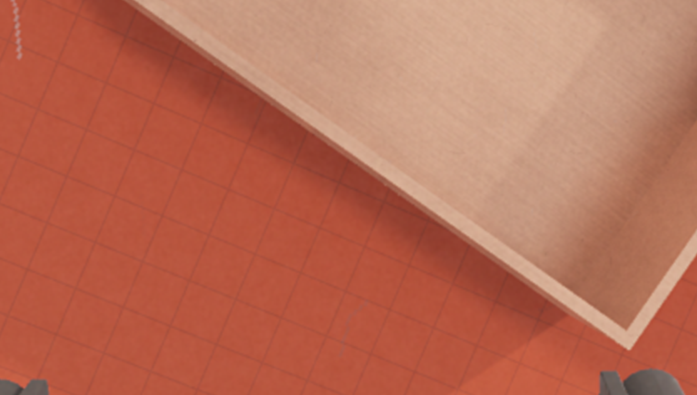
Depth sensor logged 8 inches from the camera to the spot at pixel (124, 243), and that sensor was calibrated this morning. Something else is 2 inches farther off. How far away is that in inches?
It works out to 10 inches.
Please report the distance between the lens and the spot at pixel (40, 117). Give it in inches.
The camera is 7.9 inches from the spot at pixel (40, 117).
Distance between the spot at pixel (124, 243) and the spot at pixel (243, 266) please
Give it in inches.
It comes to 0.9 inches.
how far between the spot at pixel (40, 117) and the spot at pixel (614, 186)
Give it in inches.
Straight line: 4.5 inches.
